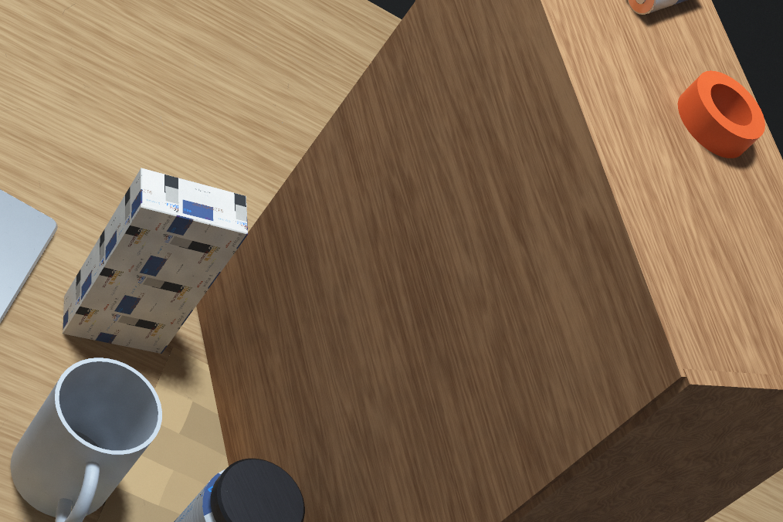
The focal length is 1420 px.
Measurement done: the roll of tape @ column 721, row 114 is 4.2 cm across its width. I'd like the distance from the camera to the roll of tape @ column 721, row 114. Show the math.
Actual span = 4.2 cm (from the question)
Opposite edges: (691, 84), (751, 145)
Apparent span = √((751 − 691)² + (145 − 84)²) = 86 px
Depth = focal length × actual span ÷ apparent span = 1420 × 4.2 ÷ 86 = 69.3 cm
